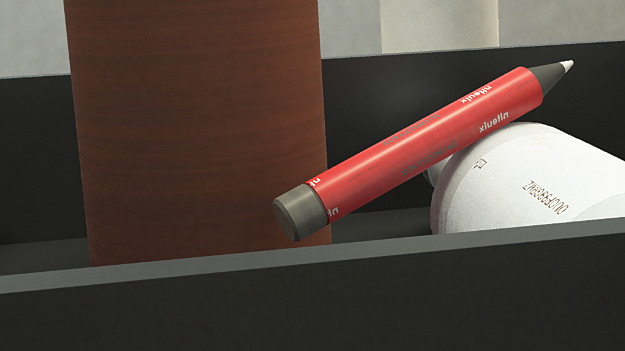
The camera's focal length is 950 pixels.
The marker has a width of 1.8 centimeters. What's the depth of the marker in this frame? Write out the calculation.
Real size = 1.8 cm, as given
Edge pixels: (415, 123), (437, 163)
Size in the image = sqrt((437 - 415)**2 + (163 - 123)**2) = 46 px
Distance = focal length * real size / size in the image = 950 * 1.8 / 46 = 37.2 cm
